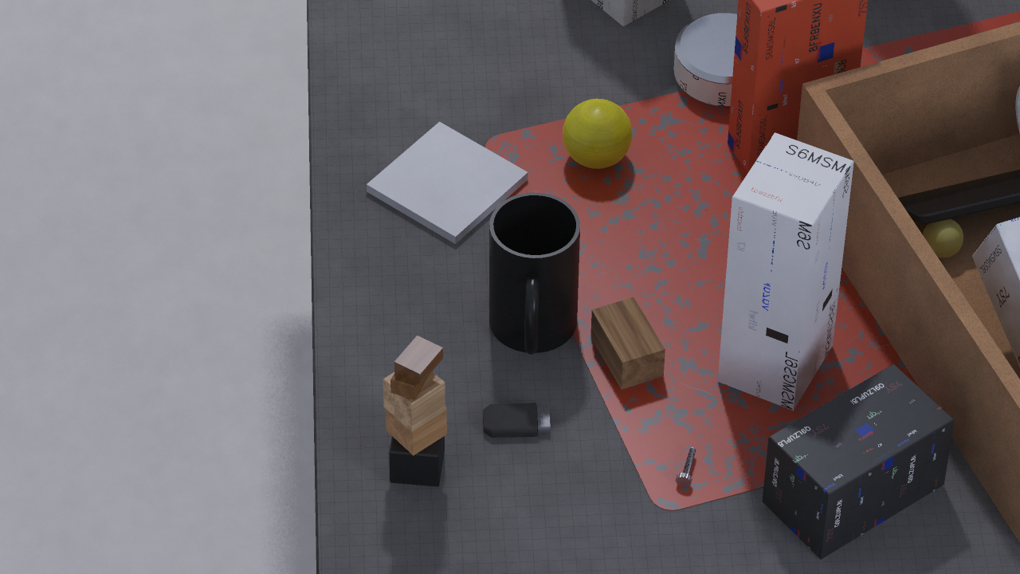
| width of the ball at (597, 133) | 6 centimetres |
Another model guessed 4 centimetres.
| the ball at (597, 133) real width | 6 centimetres |
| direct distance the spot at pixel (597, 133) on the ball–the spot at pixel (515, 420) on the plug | 28 centimetres |
